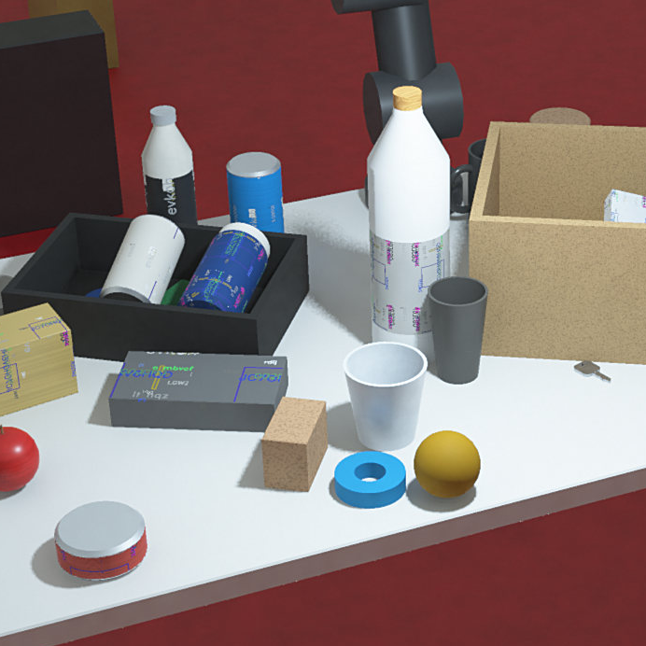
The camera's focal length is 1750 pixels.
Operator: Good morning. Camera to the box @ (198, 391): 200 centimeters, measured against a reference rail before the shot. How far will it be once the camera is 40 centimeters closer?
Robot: 160 centimeters
